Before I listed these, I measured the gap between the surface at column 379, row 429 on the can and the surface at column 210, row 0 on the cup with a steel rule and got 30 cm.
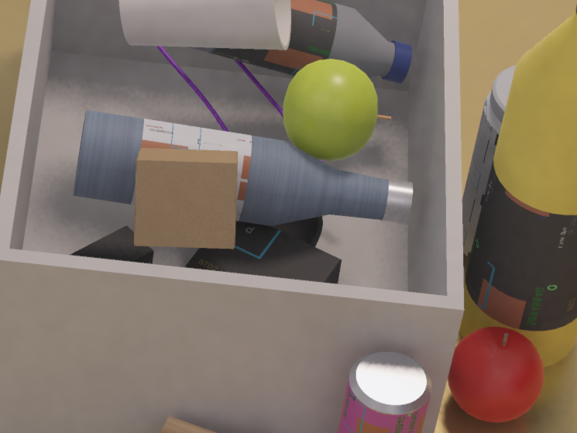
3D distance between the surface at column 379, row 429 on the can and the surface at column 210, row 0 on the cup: 30 cm
